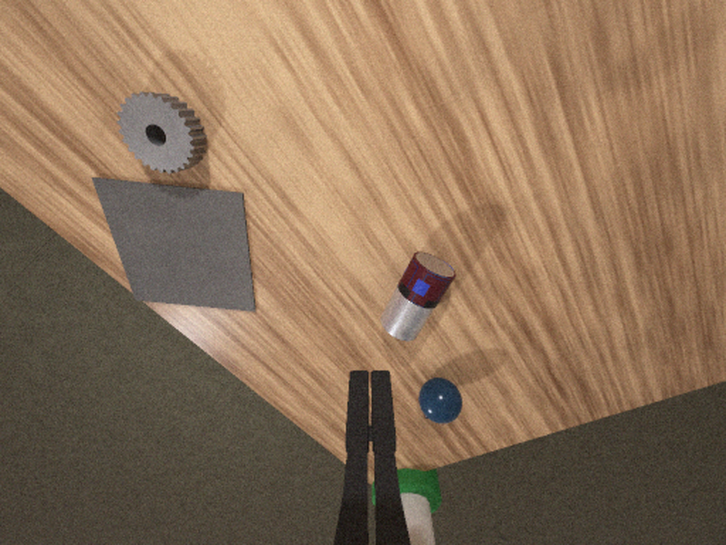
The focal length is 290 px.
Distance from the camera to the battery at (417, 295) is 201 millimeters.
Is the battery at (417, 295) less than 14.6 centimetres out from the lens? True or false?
false
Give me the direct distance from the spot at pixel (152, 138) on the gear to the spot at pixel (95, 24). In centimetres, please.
roughly 6 centimetres
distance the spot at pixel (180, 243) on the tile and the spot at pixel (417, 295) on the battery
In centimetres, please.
roughly 18.1 centimetres
